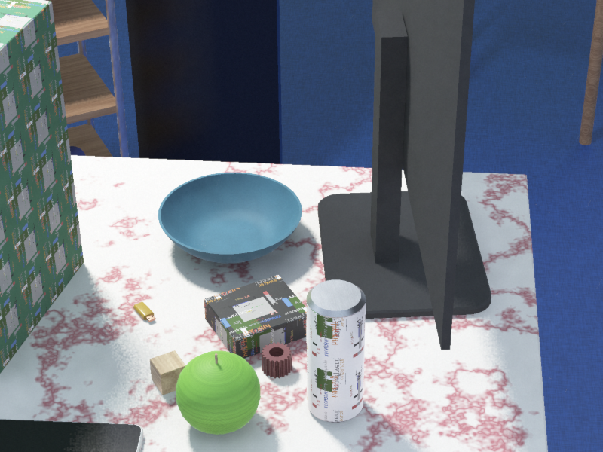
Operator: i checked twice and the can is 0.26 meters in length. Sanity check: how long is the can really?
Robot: It's 0.26 meters, as stated.
